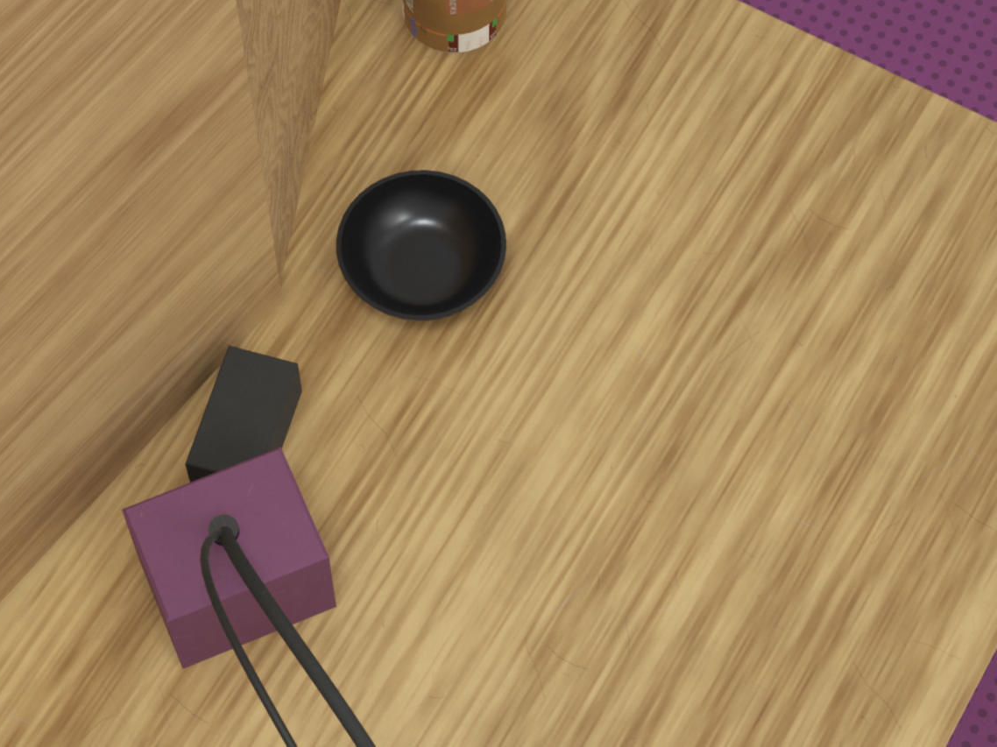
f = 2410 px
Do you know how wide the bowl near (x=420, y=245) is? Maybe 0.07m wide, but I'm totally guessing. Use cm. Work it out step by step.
Depth: about 142.4 cm
Opposite edges: (336, 245), (505, 245)
Size in pixels = 505 - 336 = 169 px
Real size = depth * size in pixels / focal length = 142.4 * 169 / 2410 = 10.0 cm
